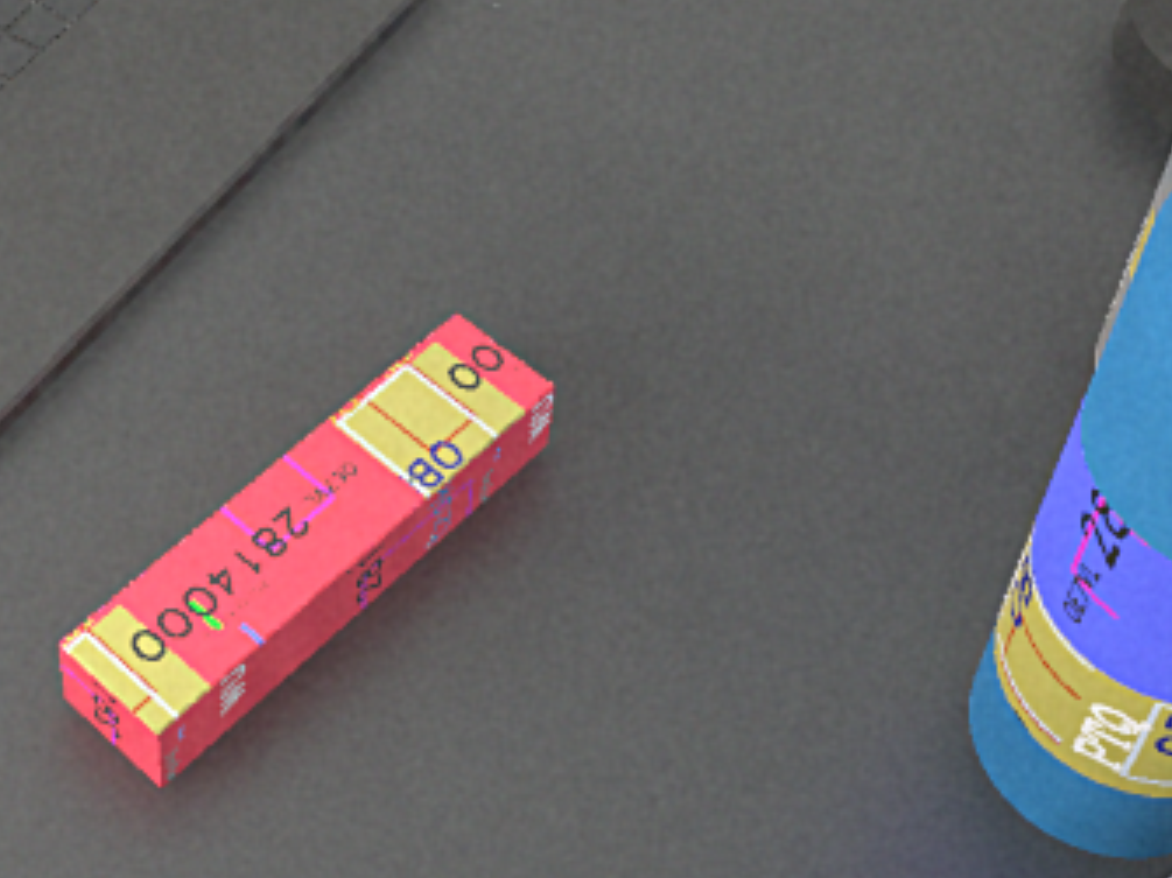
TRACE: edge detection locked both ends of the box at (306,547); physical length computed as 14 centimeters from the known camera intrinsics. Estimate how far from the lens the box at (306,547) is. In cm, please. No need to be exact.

61

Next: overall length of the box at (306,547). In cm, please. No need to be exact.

14

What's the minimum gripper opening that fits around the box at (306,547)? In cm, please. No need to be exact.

4

